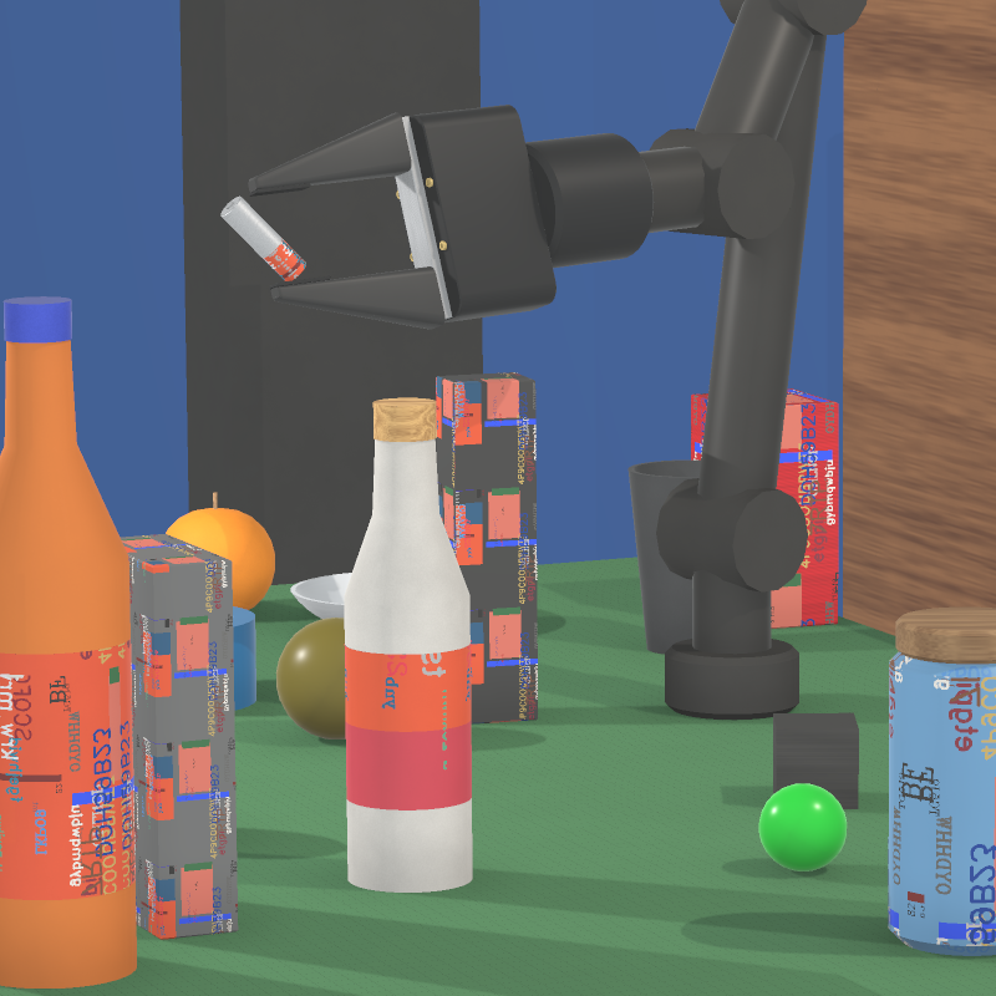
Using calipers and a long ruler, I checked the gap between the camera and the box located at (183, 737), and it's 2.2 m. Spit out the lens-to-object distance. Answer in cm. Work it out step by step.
Distance = 220.0 cm (as stated)
There's nothing to calculate: the depth is 220.0 cm.
